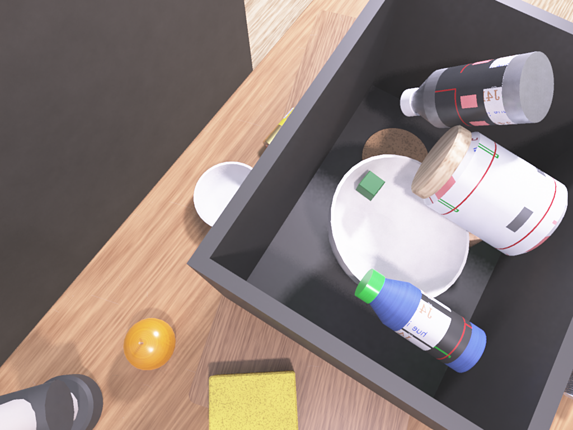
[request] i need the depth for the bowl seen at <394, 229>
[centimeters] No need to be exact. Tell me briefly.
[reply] Maybe 51 centimetres.
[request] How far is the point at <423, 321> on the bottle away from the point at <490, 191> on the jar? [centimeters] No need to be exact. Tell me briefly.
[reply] Close to 13 centimetres.
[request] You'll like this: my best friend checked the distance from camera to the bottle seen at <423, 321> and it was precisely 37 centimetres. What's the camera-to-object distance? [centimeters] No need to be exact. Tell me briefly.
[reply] According to the information above, 37 centimetres.
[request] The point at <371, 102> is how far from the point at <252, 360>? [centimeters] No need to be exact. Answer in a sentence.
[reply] It comes to 40 centimetres.
